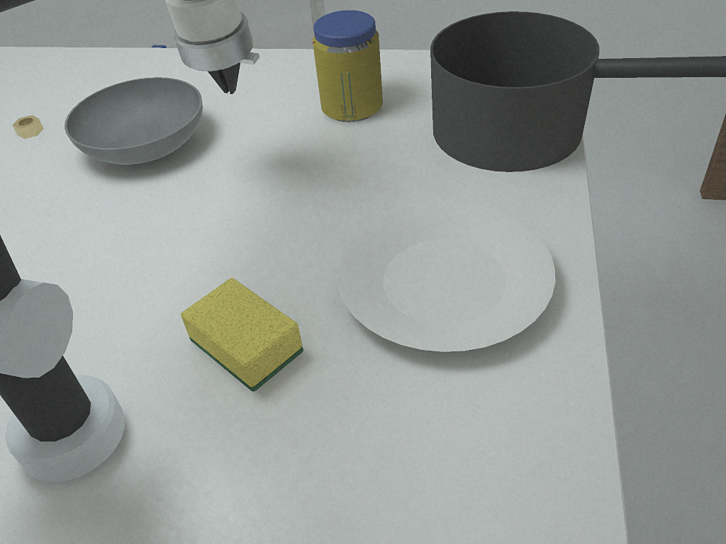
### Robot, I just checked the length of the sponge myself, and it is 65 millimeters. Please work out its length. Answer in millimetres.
65 millimeters

